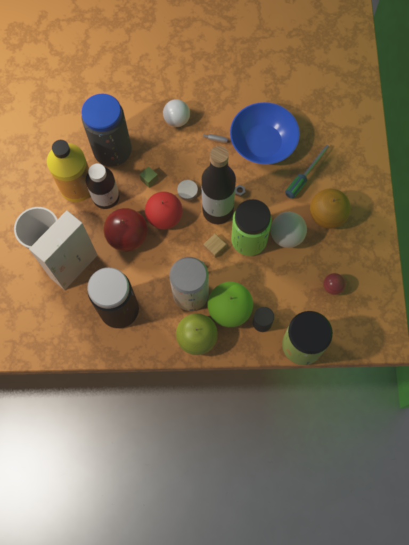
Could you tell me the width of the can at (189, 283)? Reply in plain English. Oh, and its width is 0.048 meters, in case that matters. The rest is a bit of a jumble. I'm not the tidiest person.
It's 0.048 meters, as stated.
